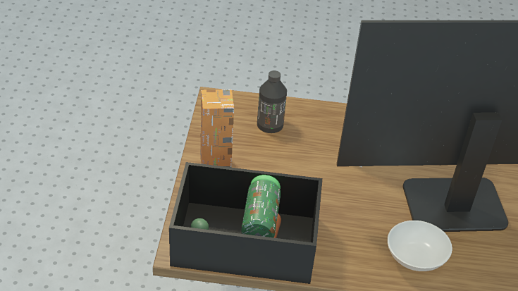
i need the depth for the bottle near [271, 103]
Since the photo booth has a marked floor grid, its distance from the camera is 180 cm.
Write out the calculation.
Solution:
Depth ≈ 180.0 cm (given)
No estimate is needed, so the answer is 180.0 cm.
